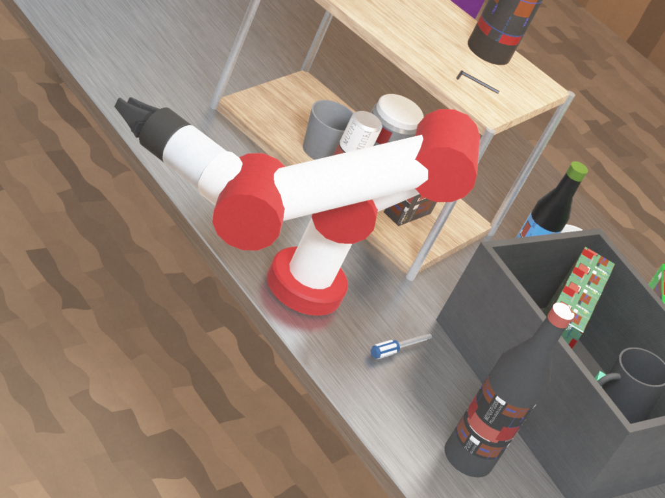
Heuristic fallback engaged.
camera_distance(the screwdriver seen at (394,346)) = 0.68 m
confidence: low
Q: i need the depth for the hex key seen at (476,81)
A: Maybe 2.22 m.
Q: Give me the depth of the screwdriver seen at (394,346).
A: It's 2.15 m away.
